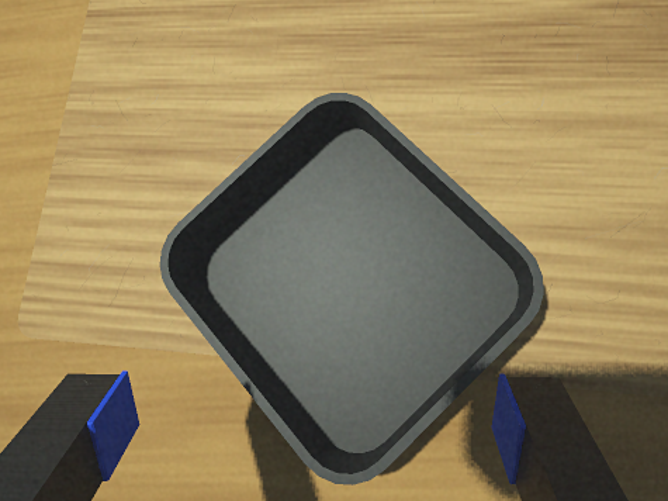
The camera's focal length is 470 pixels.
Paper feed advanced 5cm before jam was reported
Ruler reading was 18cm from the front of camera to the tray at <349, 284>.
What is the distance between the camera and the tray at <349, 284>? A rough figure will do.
The camera is separated from the tray at <349, 284> by 18cm.
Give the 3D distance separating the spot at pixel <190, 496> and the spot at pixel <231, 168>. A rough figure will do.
Taking depth into account, the spot at pixel <190, 496> and the spot at pixel <231, 168> are 13cm apart.
